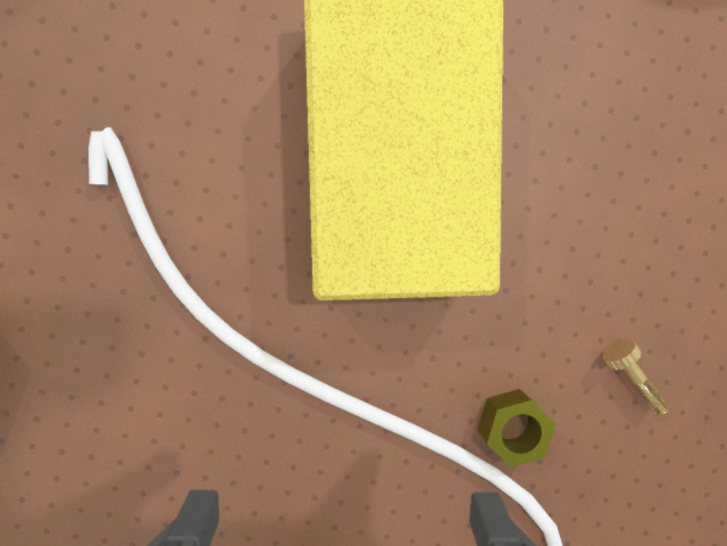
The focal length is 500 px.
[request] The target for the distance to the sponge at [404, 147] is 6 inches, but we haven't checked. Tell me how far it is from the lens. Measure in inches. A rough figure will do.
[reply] 7
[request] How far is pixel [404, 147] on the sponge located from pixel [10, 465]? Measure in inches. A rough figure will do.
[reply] 8
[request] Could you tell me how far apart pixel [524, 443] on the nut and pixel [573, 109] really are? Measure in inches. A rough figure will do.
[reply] 5
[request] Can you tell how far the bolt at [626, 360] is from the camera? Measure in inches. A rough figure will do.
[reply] 8
